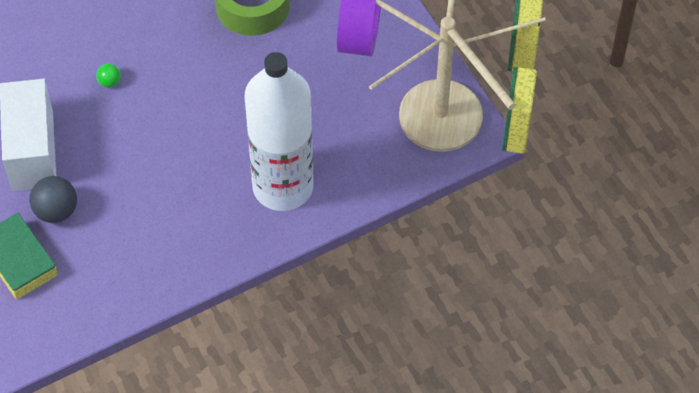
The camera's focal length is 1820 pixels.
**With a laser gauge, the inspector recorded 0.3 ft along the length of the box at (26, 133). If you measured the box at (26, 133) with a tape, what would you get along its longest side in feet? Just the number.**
0.3

